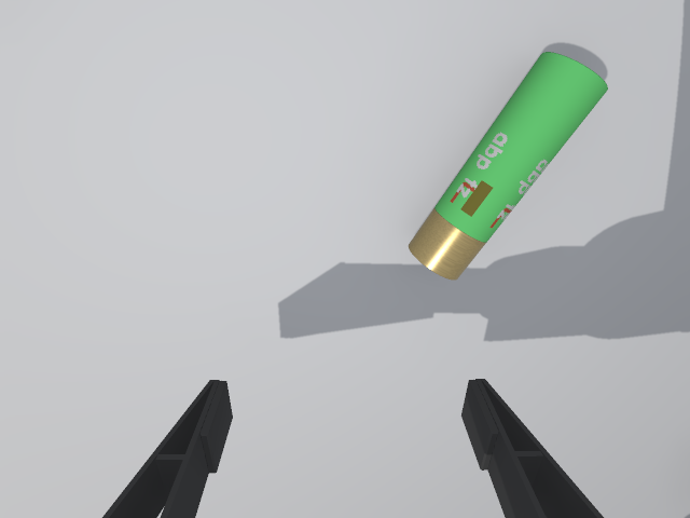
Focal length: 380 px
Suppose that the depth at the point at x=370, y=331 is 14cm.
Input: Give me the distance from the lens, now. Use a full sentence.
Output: The point at x=370, y=331 is at a depth of 14cm.
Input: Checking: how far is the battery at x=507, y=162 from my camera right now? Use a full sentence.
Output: Relative to the camera, the battery at x=507, y=162 sits at a depth of 9.5cm.
